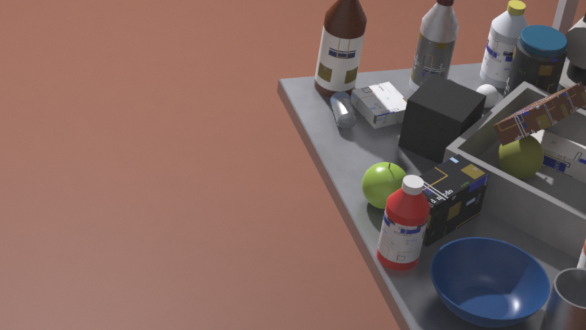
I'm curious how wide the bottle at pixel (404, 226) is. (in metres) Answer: I'd put it at 0.06 meters.
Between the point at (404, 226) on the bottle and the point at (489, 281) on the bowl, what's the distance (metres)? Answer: Approximately 0.16 meters.
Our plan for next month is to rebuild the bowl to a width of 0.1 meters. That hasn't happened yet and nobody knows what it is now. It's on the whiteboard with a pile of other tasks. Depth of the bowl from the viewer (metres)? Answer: Roughly 2.33 meters from the viewpoint.
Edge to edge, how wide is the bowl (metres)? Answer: 0.17 meters
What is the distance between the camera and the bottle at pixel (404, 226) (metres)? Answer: Estimated at 2.28 meters.
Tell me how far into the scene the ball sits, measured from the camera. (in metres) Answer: I'd say 2.68 meters.
